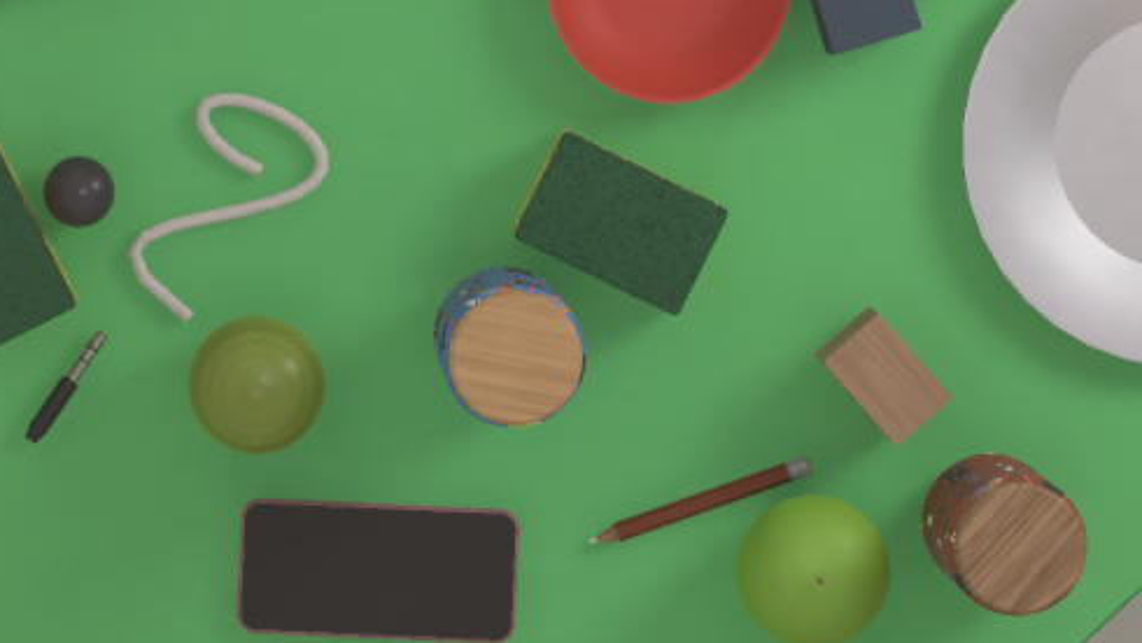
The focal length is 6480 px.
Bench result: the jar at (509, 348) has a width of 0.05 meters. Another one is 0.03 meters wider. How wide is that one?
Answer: 0.08 meters
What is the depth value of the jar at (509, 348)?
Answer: 2.32 meters
